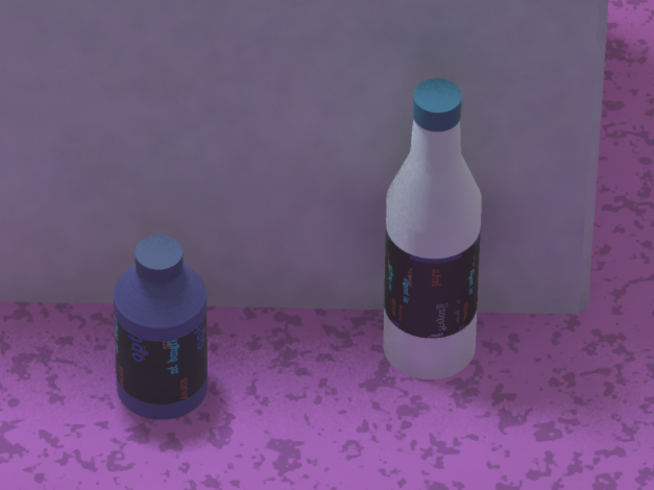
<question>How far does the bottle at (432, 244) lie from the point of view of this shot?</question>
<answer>Around 3.16 m</answer>
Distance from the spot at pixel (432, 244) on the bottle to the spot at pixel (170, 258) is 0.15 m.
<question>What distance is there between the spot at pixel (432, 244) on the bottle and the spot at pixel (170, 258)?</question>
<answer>0.15 m</answer>
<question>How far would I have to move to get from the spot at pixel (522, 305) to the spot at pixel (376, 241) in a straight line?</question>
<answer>Around 0.1 m</answer>
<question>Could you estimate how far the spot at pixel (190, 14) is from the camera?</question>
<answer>Around 2.83 m</answer>
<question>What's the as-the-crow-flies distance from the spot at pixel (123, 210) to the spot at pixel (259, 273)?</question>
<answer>Around 0.09 m</answer>
